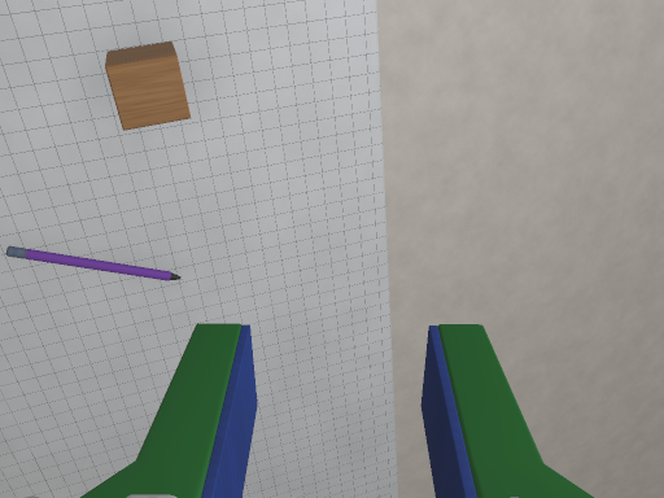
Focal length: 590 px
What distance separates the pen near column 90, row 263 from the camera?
43.4 cm

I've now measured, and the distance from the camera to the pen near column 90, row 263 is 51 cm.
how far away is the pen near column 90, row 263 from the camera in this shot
51 cm

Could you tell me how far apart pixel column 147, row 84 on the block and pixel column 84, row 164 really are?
11 cm

